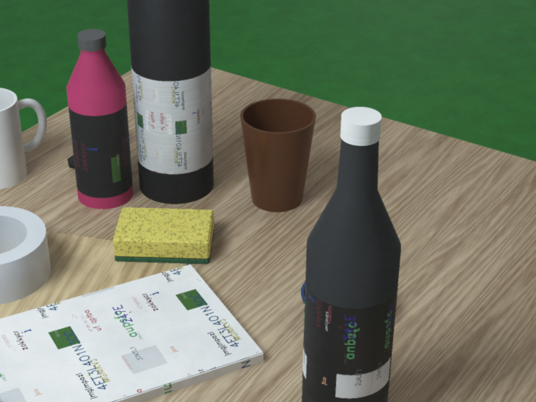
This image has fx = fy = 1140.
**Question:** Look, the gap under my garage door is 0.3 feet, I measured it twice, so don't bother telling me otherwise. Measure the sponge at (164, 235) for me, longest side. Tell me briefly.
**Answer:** I make the sponge at (164, 235) about 0.3 feet.

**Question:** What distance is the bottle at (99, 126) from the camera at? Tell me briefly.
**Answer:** That's 4.1 feet.

